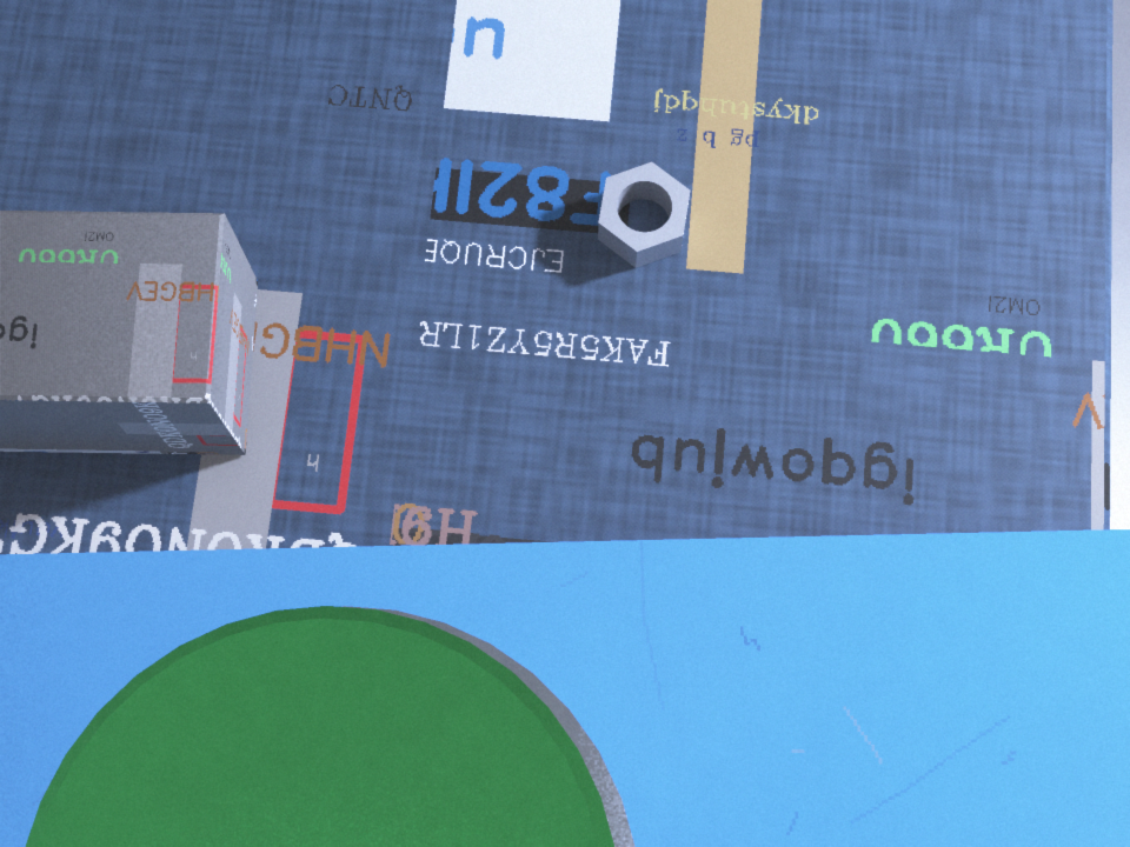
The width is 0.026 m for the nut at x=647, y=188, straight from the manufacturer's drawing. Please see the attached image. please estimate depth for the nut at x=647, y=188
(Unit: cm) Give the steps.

Physical size ~ 2.6 cm (your figure)
Edges: (602, 208), (684, 221)
Apparent size = sqrt((684 - 602)**2 + (221 - 208)**2) = 83 px
Focal length ~ 1740 px
Distance = focal length * physical size / apparent size = 1740 * 2.6 / 83 = 54.5 cm
